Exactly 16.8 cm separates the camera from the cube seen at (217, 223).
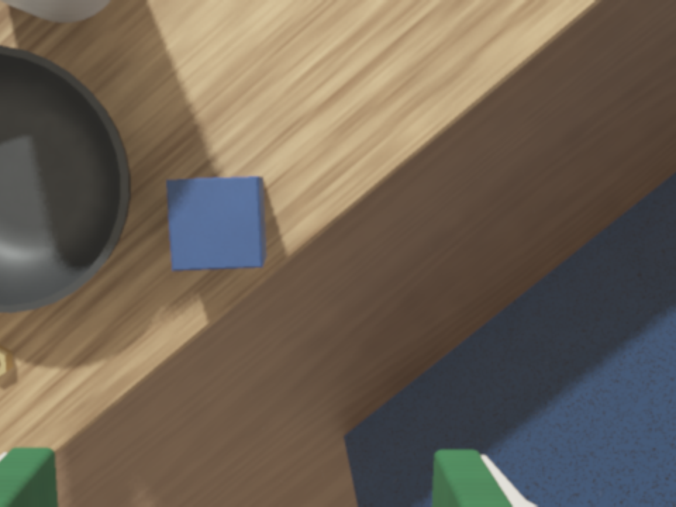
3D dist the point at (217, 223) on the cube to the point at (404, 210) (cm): 58.4
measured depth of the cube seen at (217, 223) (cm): 16.8
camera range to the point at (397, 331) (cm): 75.6
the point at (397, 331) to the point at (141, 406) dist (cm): 35.7
